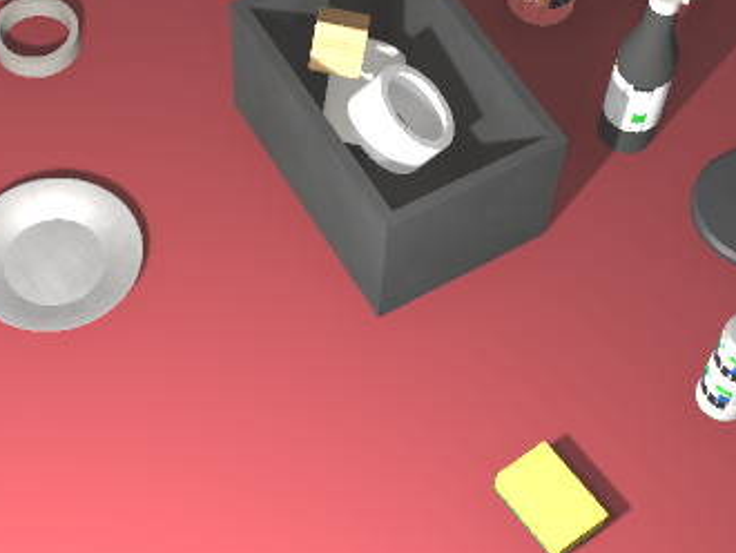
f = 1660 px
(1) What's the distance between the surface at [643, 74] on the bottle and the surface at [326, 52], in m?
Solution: 0.32m
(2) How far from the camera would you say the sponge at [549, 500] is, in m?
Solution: 1.53m
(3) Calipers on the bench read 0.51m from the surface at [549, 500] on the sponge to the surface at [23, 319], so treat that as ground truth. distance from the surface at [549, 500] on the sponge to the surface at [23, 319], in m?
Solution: 0.51m
